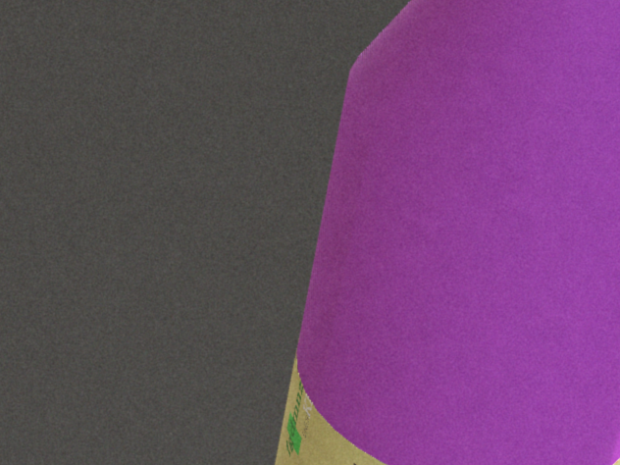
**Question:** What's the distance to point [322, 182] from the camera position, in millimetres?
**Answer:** 2383 mm

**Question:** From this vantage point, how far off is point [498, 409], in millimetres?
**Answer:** 492 mm

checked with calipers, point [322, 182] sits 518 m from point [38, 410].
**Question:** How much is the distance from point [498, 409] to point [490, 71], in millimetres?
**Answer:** 80 mm

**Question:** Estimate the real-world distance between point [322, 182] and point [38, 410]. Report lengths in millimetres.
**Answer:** I think there's been a mix-up: it looks like 518 mm, not 518 m.

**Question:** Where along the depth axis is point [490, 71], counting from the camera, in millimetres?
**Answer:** 463 mm

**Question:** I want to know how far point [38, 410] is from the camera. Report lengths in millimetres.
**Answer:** 1991 mm

